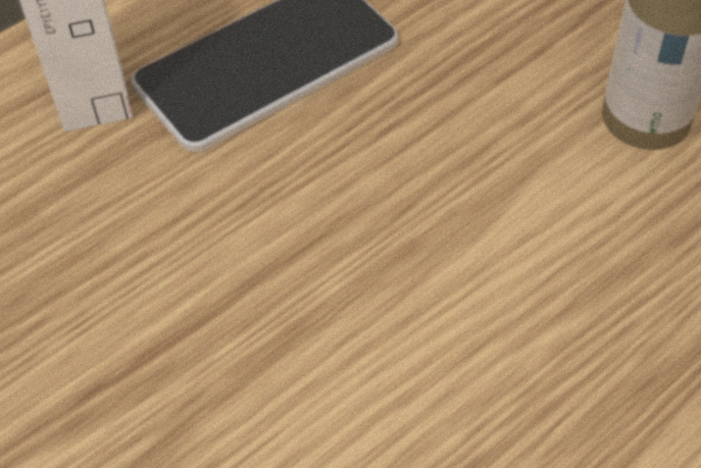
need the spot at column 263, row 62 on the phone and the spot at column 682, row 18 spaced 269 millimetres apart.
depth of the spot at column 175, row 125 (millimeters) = 686
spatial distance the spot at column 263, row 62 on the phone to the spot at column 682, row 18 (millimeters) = 253
